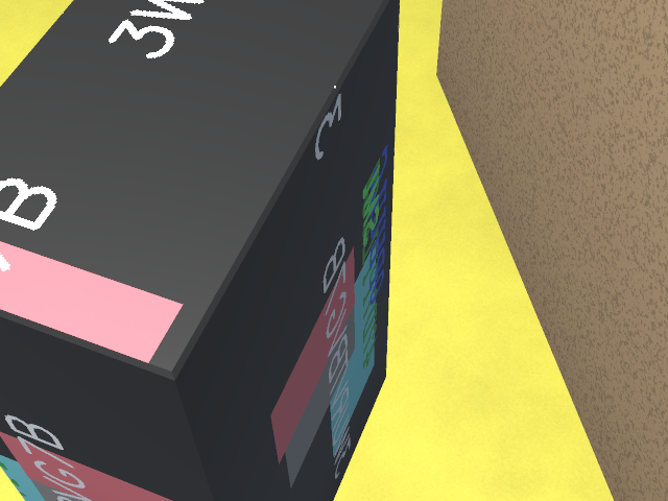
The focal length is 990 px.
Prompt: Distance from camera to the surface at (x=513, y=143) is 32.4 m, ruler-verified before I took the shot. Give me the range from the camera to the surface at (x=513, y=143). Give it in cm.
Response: I think there's been a mix-up: it looks like 32.4 centimeters, not 32.4 m.

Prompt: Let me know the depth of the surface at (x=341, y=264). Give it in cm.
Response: 21.7 centimeters, roughly.

